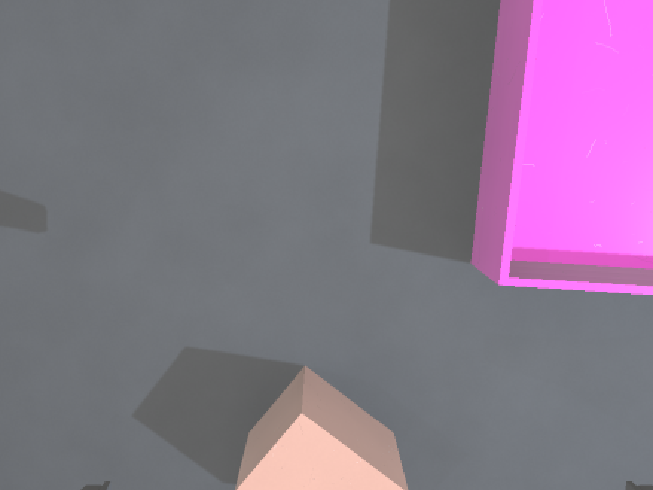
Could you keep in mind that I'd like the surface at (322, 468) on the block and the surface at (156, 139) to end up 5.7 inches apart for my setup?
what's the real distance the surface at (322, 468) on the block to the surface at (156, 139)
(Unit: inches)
5.4 inches
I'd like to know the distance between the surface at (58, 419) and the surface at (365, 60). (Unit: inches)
7.7 inches
